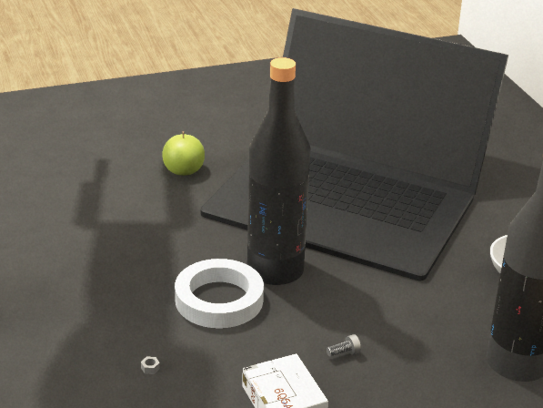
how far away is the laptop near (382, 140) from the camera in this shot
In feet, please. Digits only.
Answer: 5.5
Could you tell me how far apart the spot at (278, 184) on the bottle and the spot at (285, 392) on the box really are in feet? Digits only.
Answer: 0.9
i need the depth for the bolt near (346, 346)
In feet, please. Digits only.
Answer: 4.4
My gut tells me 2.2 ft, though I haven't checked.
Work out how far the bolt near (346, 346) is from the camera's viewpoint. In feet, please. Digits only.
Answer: 4.4
